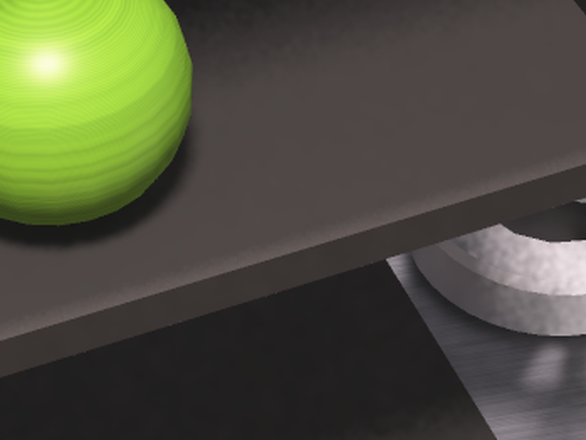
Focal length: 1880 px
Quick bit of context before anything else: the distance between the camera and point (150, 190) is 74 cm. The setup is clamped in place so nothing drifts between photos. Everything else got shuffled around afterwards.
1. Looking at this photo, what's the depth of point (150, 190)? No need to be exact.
74 cm
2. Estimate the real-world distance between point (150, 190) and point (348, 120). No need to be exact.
9 cm
